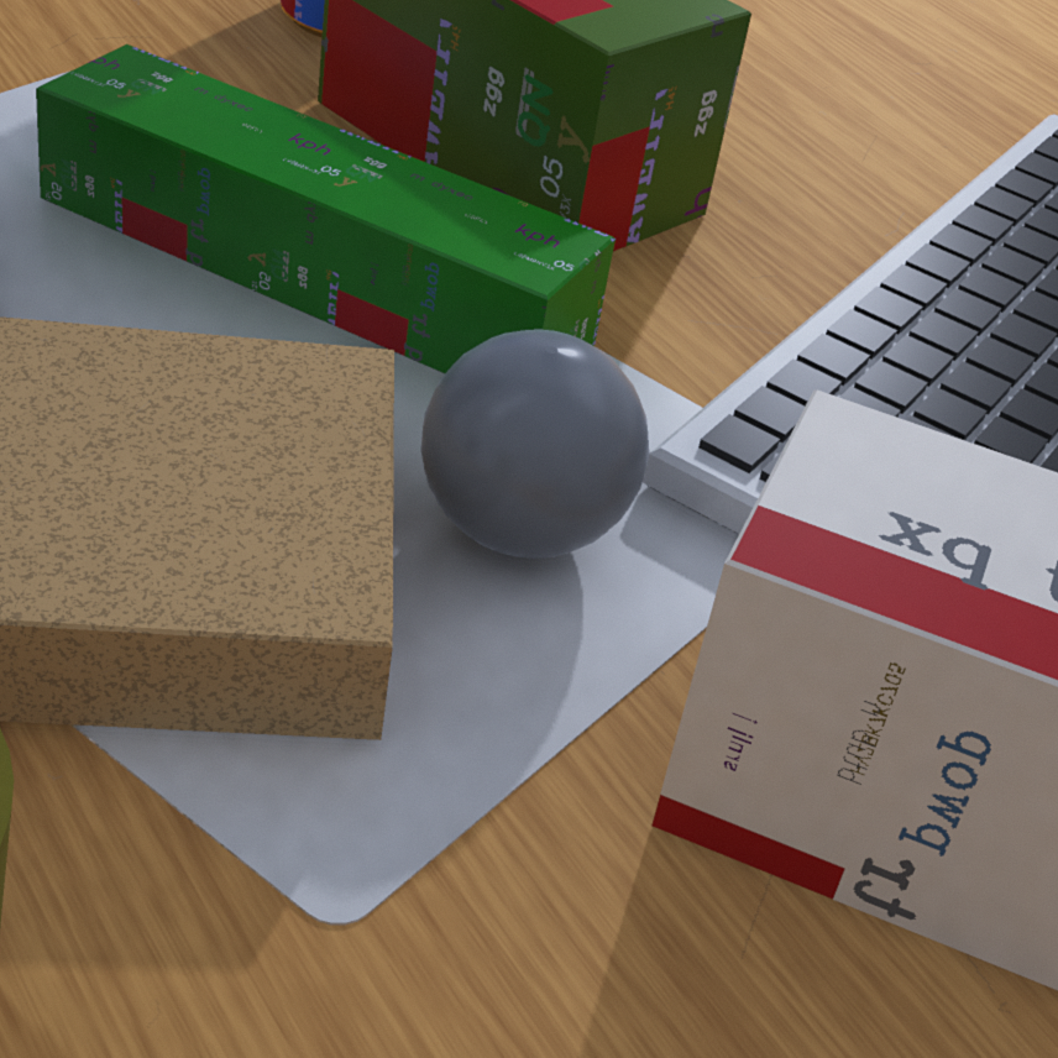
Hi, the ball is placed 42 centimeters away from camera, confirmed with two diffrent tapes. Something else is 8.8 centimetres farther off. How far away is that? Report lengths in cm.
50.8 centimetres.
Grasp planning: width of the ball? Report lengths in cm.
Approx. 5.7 centimetres.
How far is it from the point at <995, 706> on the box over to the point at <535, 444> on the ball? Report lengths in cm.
Approx. 13.3 centimetres.
